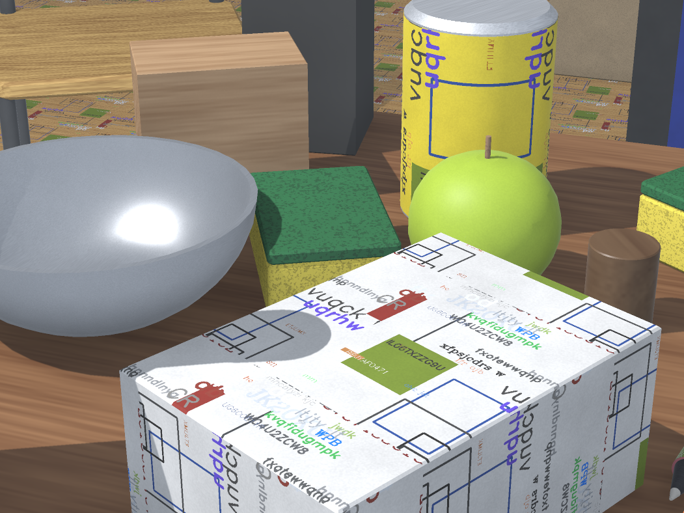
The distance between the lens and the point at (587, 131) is 126.3 inches.
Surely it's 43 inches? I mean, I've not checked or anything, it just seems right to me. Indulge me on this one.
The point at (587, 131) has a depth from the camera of 126.3 inches.
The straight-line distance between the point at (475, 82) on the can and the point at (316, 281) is 4.9 inches.
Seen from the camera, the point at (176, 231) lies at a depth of 25.3 inches.
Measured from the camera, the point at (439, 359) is 17.2 inches away.
